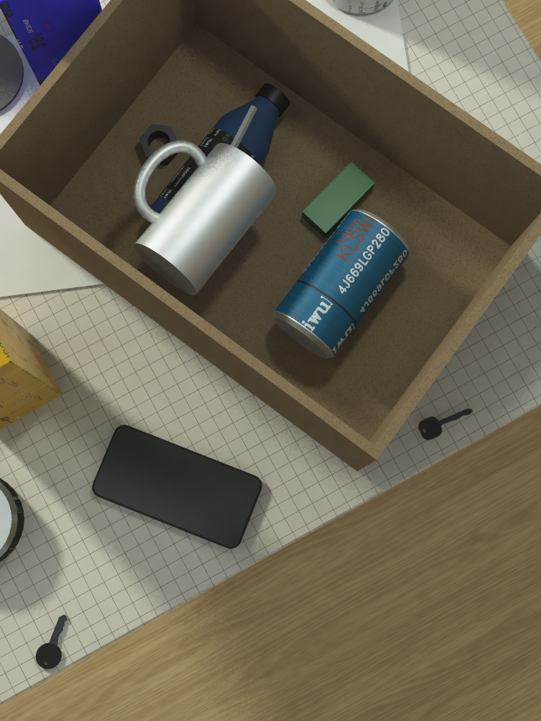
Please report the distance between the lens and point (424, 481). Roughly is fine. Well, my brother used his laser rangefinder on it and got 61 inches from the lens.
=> 61 inches
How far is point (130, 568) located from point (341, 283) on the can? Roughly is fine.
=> 12 inches
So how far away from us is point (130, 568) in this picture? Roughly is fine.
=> 37 inches
